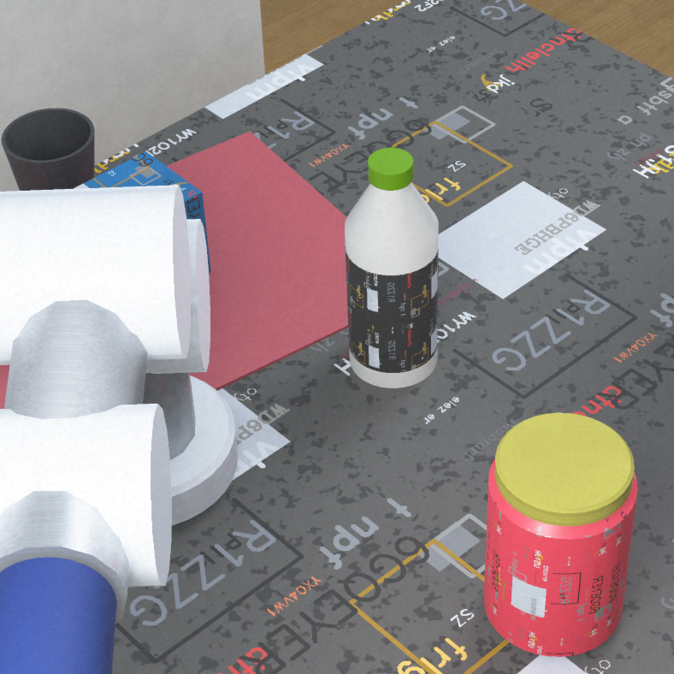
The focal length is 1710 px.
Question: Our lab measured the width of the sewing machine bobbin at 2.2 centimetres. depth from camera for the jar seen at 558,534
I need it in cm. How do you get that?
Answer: True span ≈ 8.3 cm
Edge pixels: (486, 531), (630, 538)
Apparent span = √((630 - 486)² + (538 - 531)²) = 144 px
Depth = focal length · true span / apparent span = 1710 · 8.3 / 144 = 98.6 cm
